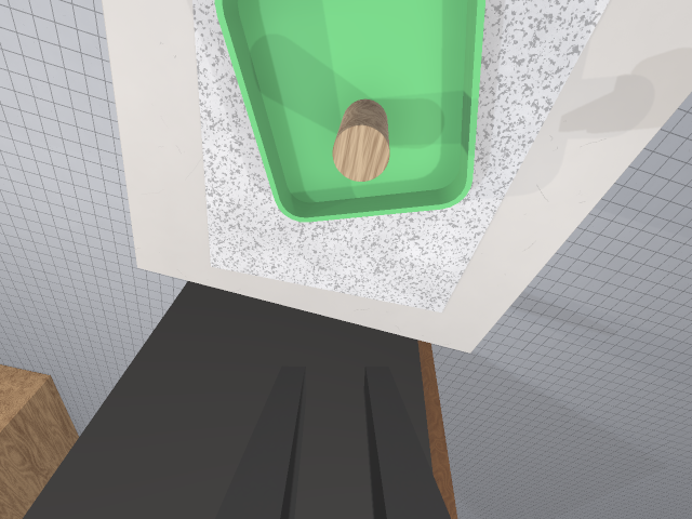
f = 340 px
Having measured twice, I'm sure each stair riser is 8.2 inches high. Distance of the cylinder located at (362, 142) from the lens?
About 10.2 inches.

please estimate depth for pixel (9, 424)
About 65.3 inches.

